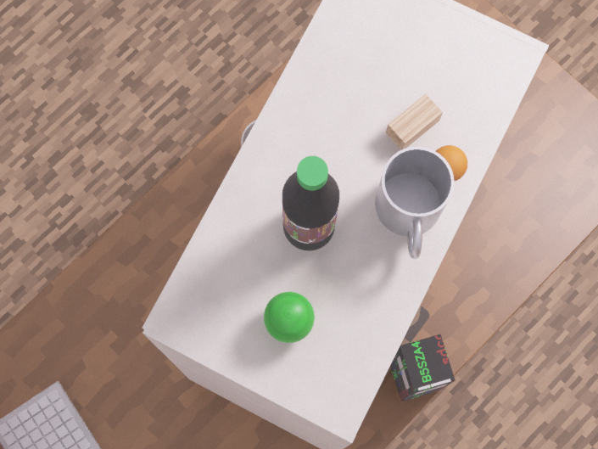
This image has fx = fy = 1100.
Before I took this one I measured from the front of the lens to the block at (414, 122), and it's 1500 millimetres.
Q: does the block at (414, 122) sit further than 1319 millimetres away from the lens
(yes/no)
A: Yes.
